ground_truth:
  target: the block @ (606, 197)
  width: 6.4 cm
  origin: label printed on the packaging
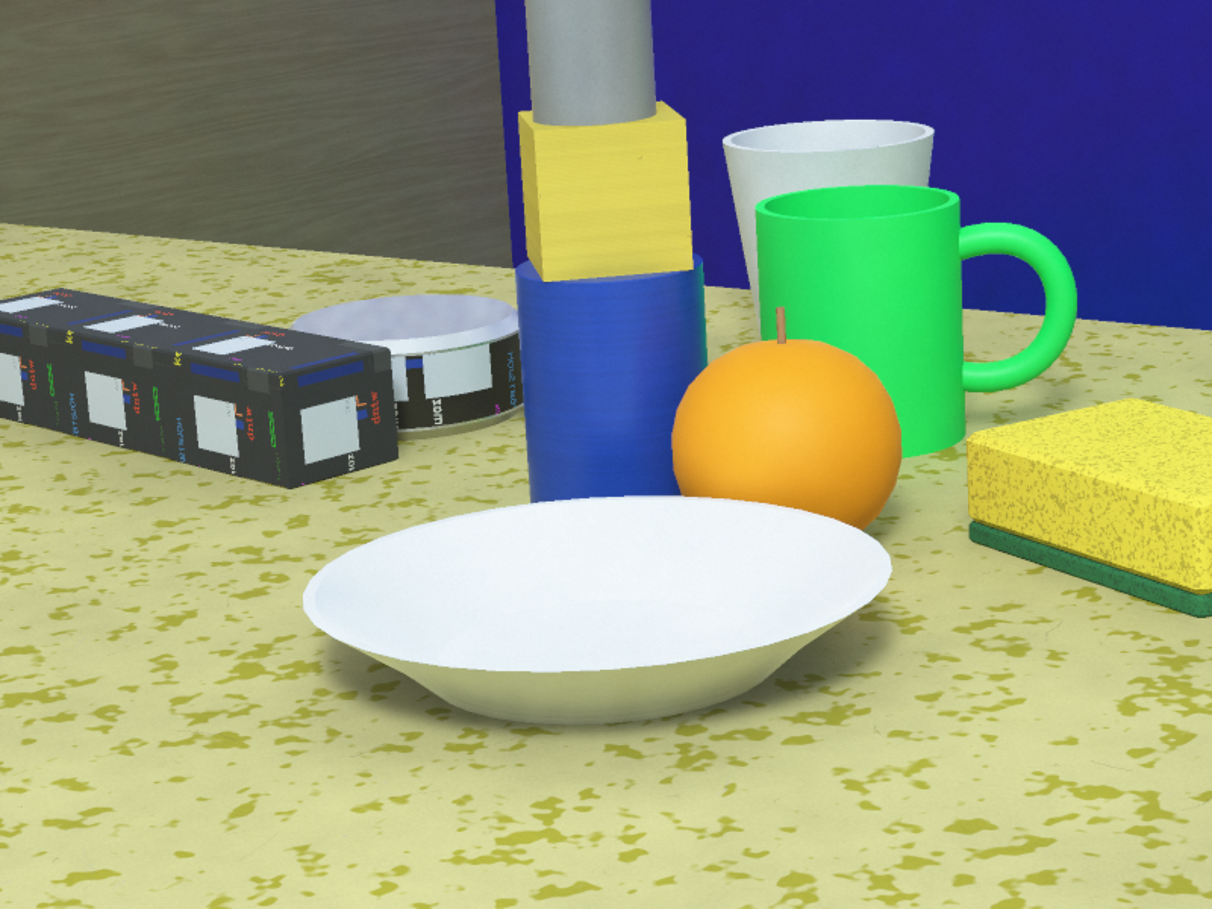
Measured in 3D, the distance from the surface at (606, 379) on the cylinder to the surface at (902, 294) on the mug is 16.1 cm.
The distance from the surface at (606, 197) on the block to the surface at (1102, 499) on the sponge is 22 cm.
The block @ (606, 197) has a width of 6.4 cm.
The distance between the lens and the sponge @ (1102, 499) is 99.7 cm.
